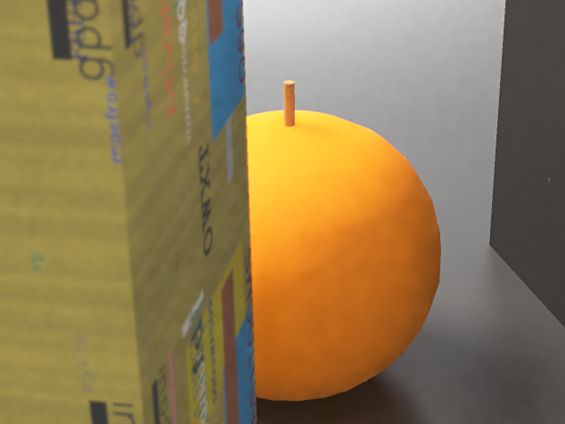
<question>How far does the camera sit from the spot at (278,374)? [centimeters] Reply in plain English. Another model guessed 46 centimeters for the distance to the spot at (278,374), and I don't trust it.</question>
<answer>Along the camera's viewing axis, the spot at (278,374) is 25.2cm out.</answer>
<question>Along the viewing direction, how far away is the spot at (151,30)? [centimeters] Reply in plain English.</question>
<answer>Seen from the camera, the spot at (151,30) lies at a depth of 12.9cm.</answer>
